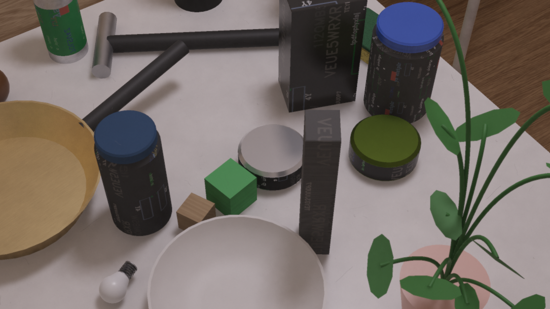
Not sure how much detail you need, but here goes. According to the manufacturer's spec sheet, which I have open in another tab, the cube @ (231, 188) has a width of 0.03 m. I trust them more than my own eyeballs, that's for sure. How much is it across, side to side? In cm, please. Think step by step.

True span = 3.0 cm (given)
No estimate is needed, so the answer is 3.0 cm.
